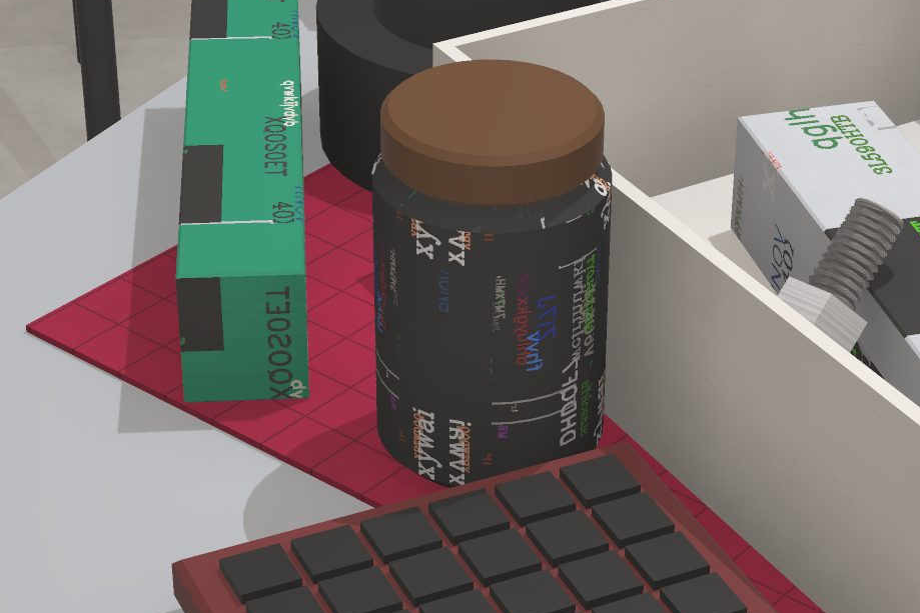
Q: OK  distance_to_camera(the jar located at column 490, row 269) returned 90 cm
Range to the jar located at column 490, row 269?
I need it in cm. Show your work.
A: Distance = 90.0 cm (from the question)
So the depth is 90.0 cm.
